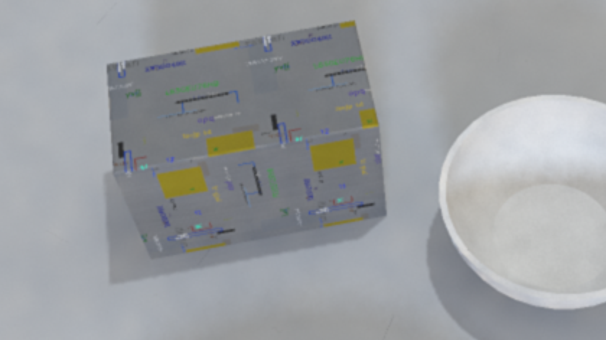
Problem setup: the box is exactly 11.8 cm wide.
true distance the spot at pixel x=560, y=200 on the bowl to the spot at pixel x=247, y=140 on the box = 16.3 cm
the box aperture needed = 11.8 cm
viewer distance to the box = 50.7 cm
